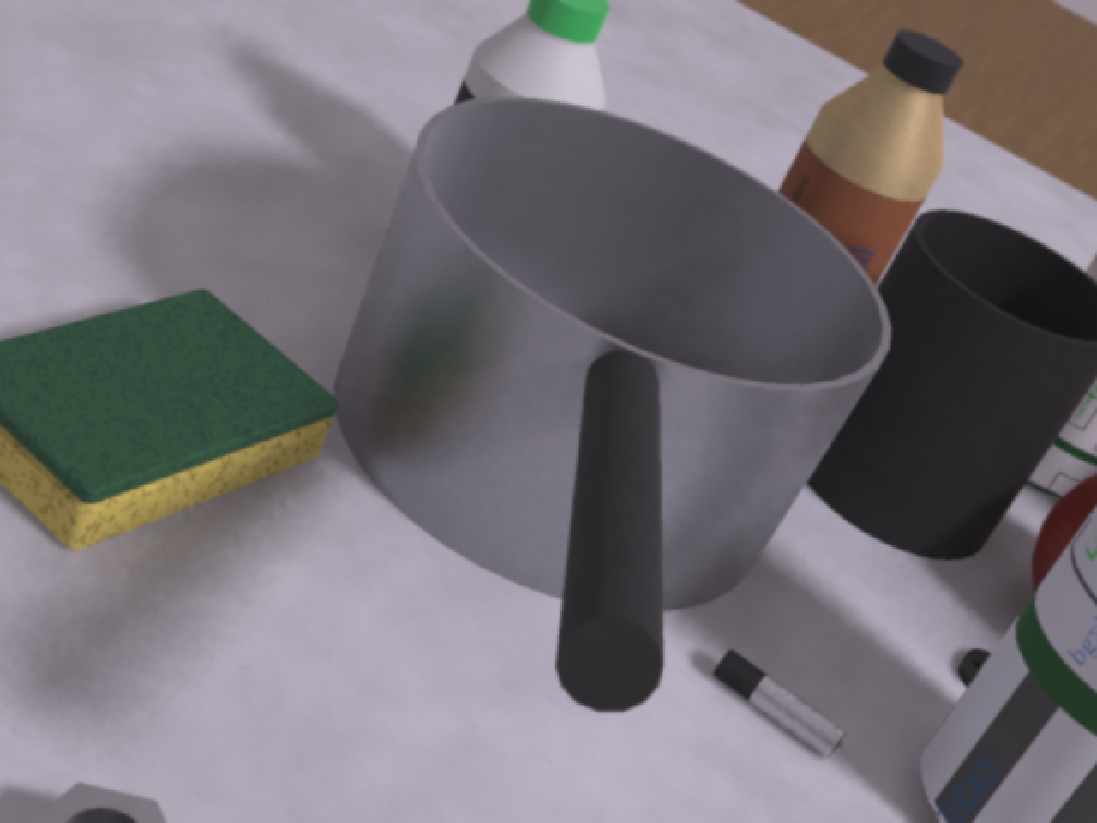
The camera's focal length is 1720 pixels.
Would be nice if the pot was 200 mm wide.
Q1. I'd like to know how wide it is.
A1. 158 mm

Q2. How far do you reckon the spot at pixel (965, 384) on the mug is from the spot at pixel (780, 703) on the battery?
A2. 150 mm

